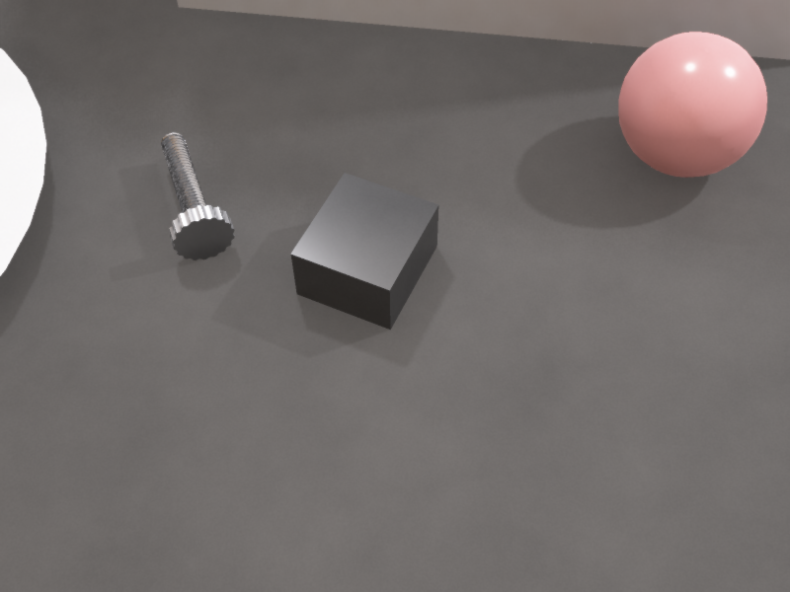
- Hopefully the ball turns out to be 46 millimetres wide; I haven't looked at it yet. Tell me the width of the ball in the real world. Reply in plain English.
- Edge to edge, the ball spans 55 millimetres.
